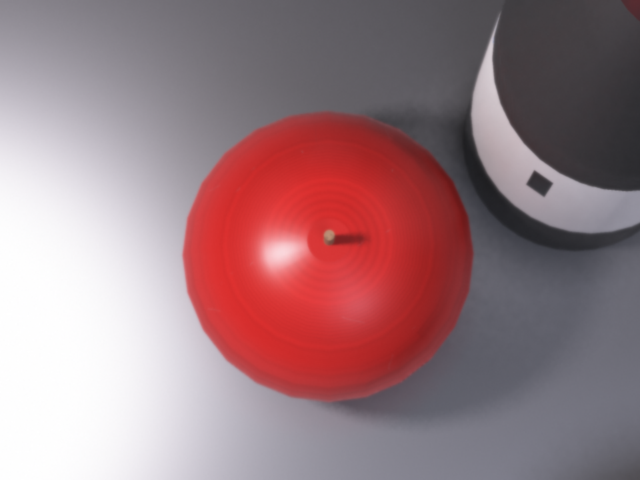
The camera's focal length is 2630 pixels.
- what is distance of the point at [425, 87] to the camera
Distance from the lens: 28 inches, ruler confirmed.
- 28 inches
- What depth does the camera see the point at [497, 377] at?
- 28 inches
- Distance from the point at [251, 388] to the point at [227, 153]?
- 3 inches
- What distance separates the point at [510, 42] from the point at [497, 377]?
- 6 inches
